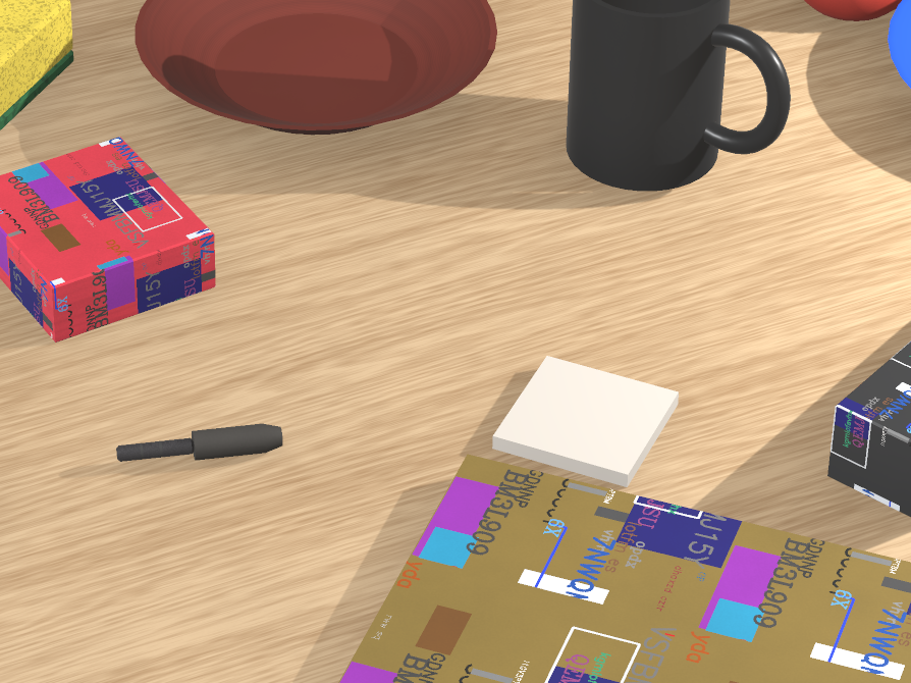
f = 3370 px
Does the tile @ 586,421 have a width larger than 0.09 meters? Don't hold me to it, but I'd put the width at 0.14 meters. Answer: No.
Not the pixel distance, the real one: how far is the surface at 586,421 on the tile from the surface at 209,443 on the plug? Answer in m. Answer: 0.15 meters.
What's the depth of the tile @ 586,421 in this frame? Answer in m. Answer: 1.33 meters.
